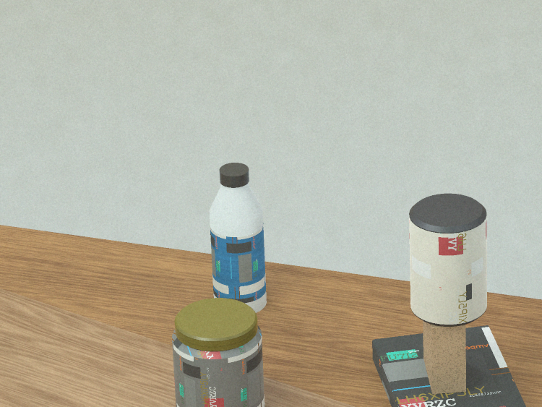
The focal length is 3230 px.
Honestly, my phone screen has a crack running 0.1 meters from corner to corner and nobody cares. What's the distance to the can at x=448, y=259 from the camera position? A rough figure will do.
Close to 3.1 meters.
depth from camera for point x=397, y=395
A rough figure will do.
Its depth is about 3.1 meters.
